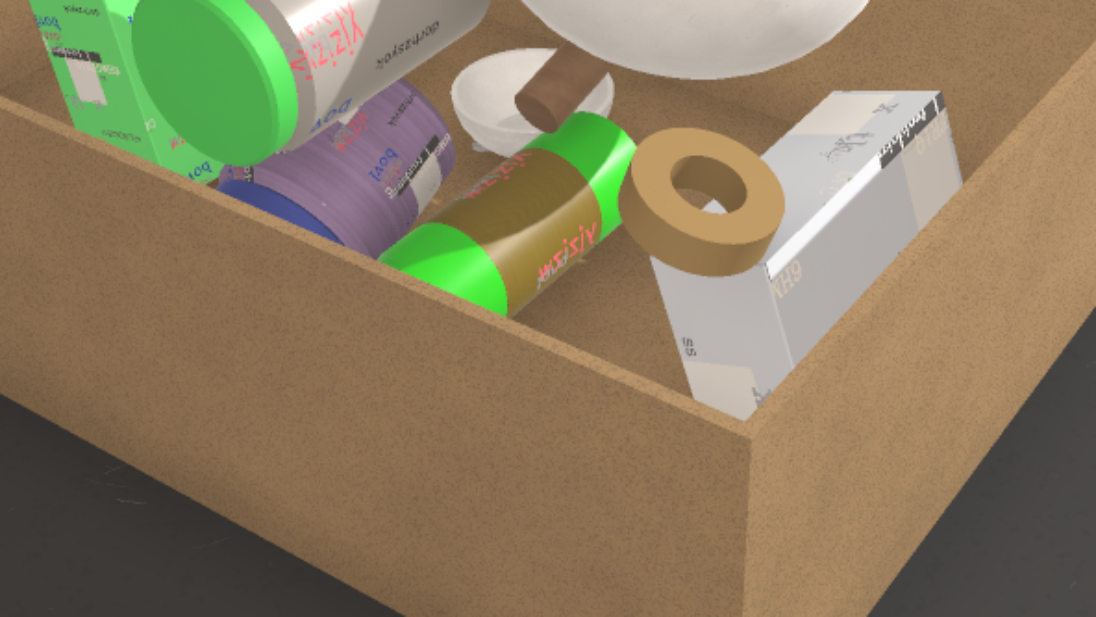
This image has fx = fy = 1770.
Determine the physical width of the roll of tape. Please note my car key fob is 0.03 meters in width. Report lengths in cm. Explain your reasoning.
Depth ~ 69.0 cm
Endpoints: (630, 167), (771, 237)
Span in the image = sqrt((771 - 630)**2 + (237 - 167)**2) = 157 px
Real span = depth * span in the image / focal length = 69.0 * 157 / 1770 = 6.1 cm
